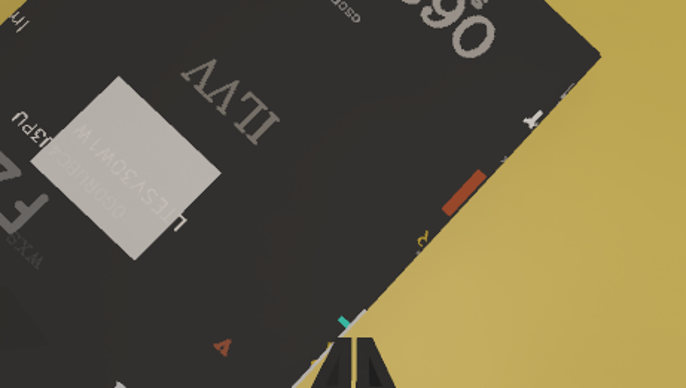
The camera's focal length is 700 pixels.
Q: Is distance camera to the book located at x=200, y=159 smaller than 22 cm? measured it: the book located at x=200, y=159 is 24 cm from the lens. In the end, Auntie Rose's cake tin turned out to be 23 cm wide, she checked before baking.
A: no
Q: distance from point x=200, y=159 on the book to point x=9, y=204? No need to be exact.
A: about 6 cm
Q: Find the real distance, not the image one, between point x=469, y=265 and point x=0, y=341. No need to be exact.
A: about 16 cm
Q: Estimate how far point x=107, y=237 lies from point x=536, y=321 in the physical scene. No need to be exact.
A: about 16 cm
